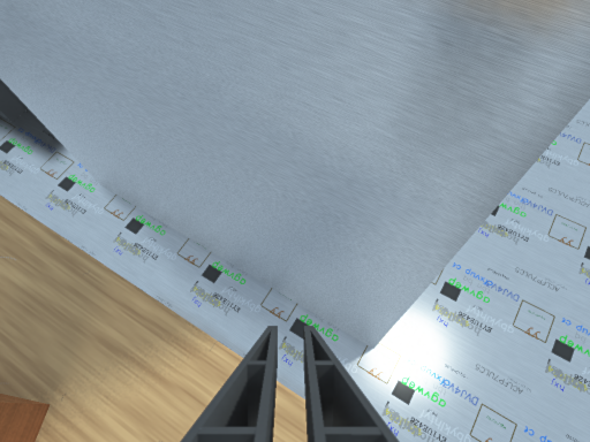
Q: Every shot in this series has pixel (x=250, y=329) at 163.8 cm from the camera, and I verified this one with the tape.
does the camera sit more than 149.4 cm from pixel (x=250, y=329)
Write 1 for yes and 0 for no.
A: 1
